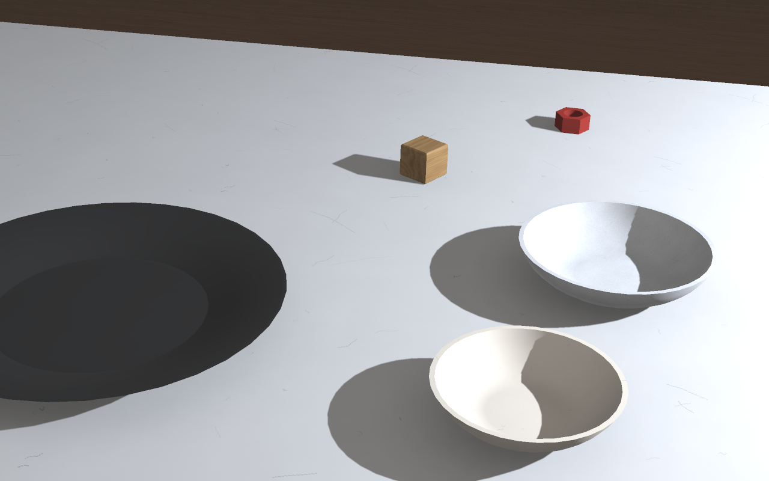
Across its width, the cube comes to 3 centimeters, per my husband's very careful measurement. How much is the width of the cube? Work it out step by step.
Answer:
True span = 3.0 cm (given)
So the width is 3.0 cm.
